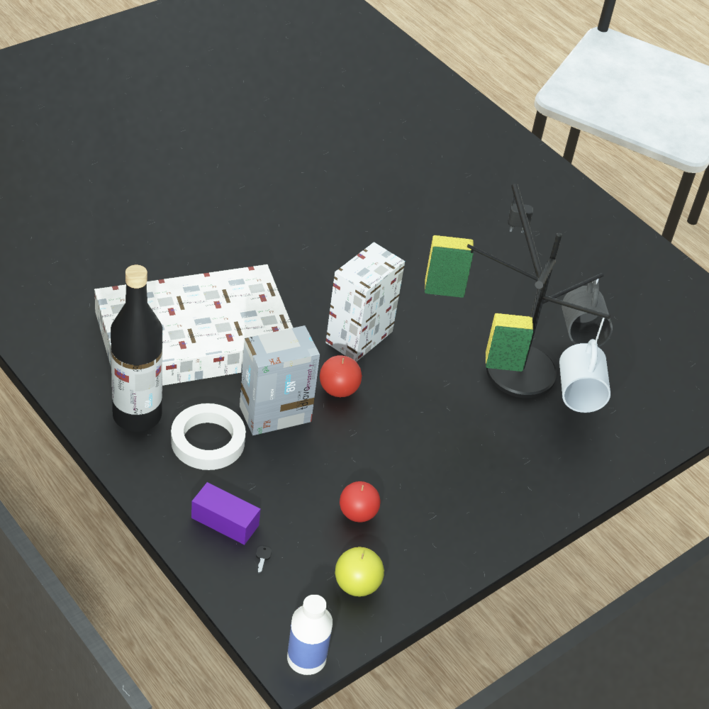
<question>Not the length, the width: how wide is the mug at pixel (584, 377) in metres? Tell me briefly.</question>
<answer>Just about 0.07 meters.</answer>
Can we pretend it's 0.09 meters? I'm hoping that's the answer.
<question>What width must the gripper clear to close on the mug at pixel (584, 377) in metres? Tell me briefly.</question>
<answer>0.07 meters wide.</answer>
